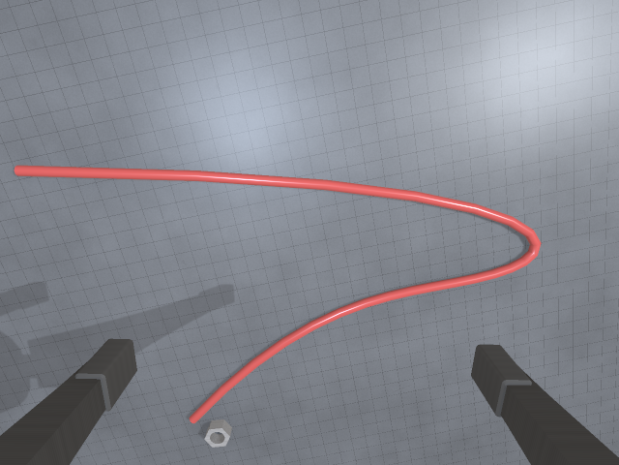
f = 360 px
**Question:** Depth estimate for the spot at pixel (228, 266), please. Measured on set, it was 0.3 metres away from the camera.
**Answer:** 0.3 metres

